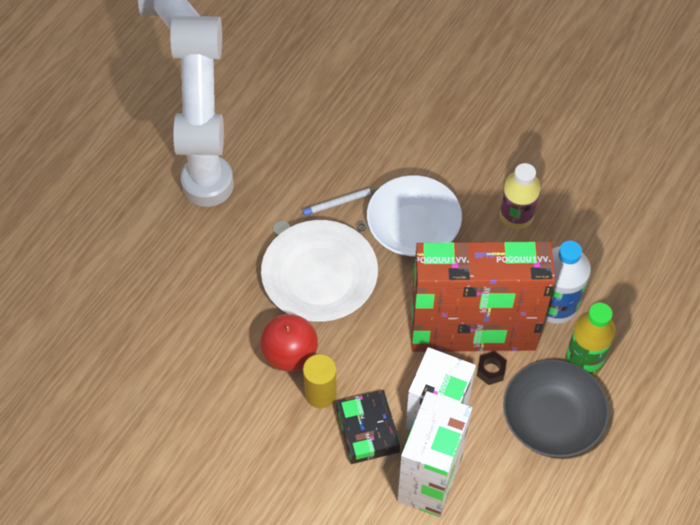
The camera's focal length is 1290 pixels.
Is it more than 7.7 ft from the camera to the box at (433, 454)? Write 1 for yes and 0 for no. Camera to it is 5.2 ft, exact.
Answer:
0
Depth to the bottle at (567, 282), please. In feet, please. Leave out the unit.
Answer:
5.8
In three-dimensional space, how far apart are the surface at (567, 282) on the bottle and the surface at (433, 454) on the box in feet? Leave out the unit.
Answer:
1.1
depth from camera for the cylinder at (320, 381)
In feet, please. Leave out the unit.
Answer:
5.7
